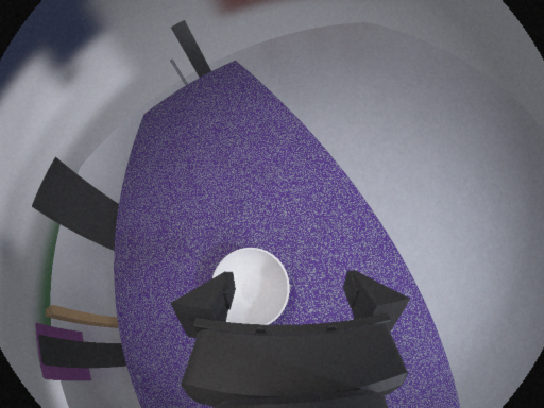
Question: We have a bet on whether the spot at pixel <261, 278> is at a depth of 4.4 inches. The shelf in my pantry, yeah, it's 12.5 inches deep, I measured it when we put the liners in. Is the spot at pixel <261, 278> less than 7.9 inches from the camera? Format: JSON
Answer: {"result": false}

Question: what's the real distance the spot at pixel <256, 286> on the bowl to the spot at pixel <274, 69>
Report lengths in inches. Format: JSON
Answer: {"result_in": 103.7}

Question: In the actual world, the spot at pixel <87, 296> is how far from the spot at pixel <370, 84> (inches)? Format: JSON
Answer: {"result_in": 148.3}

